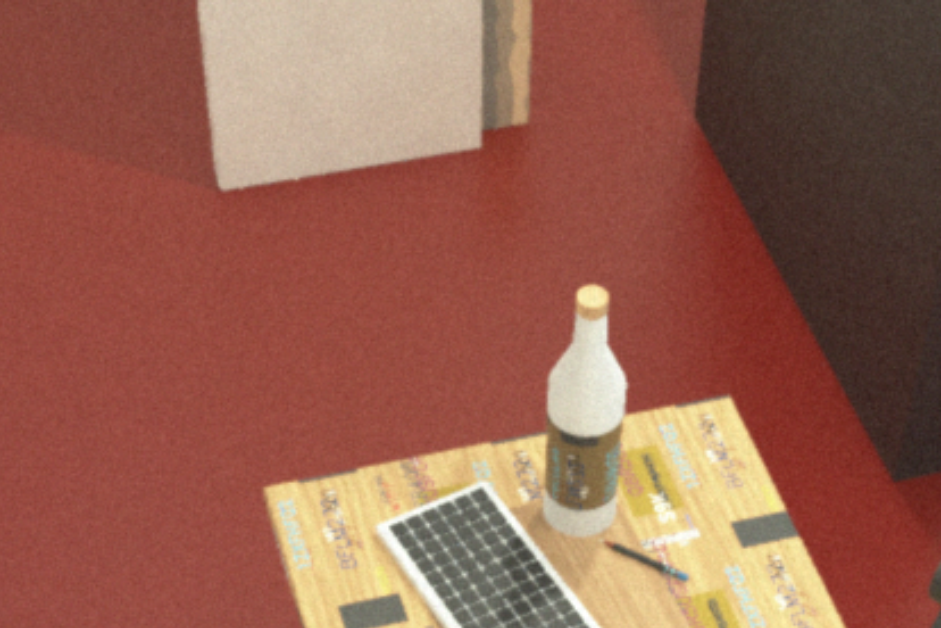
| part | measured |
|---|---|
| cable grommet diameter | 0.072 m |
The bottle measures 0.07 m across.
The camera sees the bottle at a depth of 2.18 m.
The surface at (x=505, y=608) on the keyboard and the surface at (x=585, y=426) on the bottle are 0.2 m apart.
